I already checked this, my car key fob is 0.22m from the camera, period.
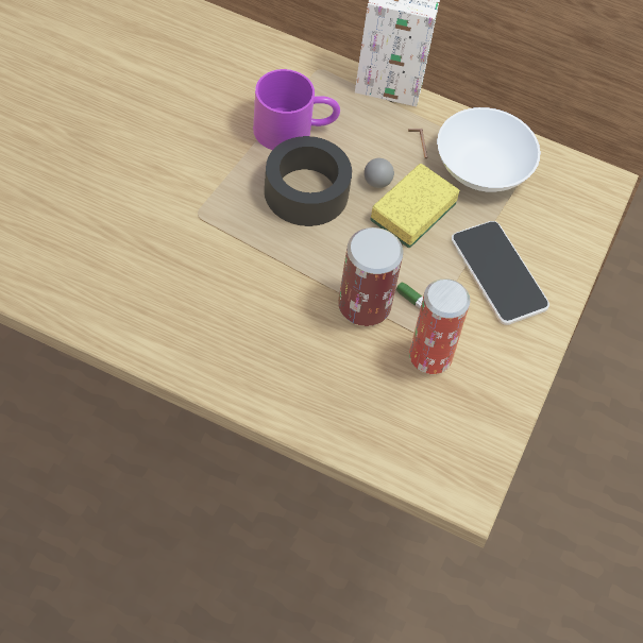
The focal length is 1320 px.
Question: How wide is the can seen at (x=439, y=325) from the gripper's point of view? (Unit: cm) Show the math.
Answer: Depth ≈ 151.0 cm
Endpoints: (417, 321), (460, 332)
Apparent size = sqrt((460 - 417)^2 + (332 - 321)^2) = 44 px
Actual size = depth * apparent size / focal length = 151.0 * 44 / 1320 = 5.0 cm
